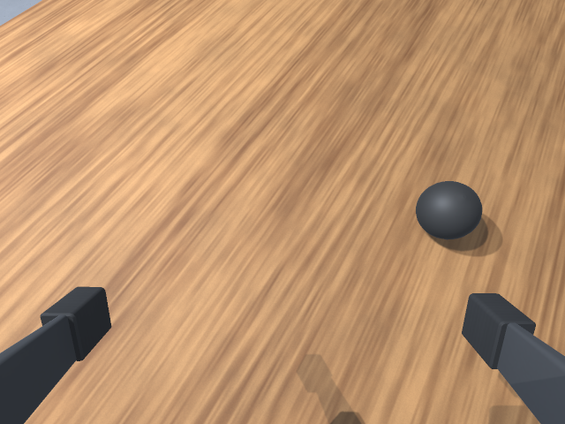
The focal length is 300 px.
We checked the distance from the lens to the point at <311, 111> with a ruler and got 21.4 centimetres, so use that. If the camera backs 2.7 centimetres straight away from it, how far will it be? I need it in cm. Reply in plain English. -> That comes to 24.1 centimetres.
